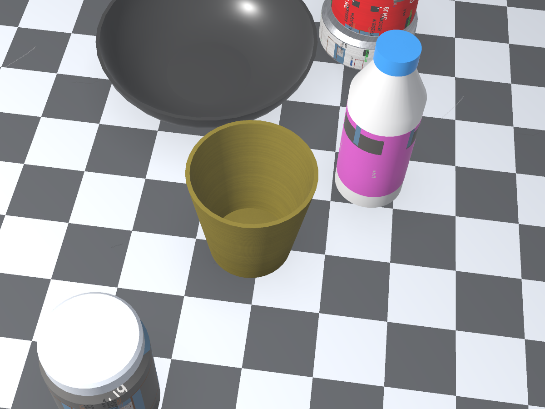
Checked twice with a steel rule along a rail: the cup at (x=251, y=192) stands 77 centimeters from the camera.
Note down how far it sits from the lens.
77 centimeters, going by the figure you gave.
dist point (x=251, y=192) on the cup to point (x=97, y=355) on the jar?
It comes to 25.2 centimeters.
